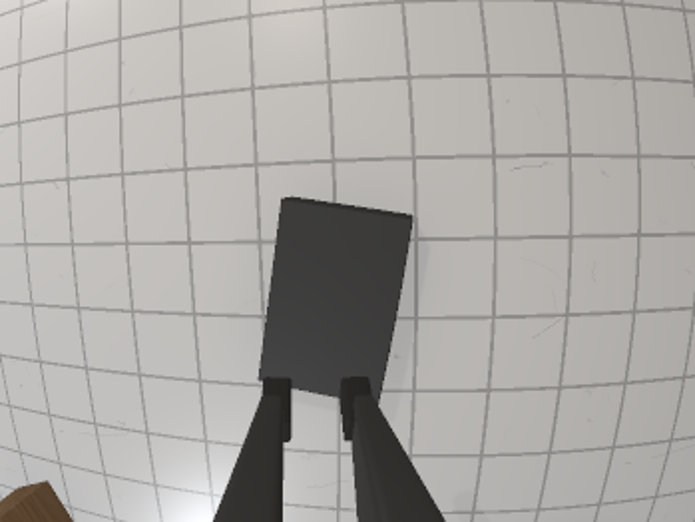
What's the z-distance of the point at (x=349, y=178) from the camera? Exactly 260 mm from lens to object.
260 mm.
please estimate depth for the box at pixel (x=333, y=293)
~244 mm.
